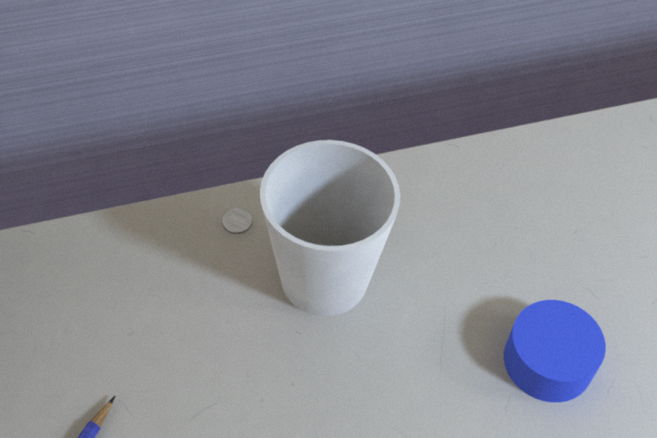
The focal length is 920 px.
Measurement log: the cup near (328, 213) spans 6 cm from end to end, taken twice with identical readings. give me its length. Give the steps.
True span = 6.0 cm, as given
There's nothing to calculate: the length is 6.0 cm.
